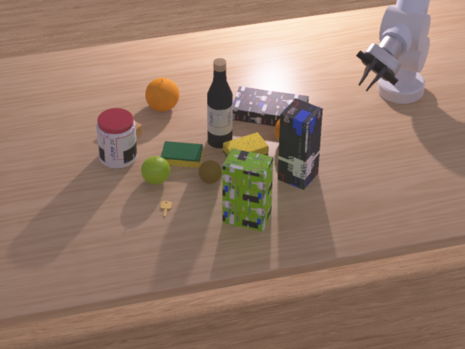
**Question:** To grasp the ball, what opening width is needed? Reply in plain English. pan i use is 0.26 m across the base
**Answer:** In reality, the ball is 0.05 m wide.

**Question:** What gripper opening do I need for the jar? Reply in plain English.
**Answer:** In reality, the jar is 0.09 m wide.

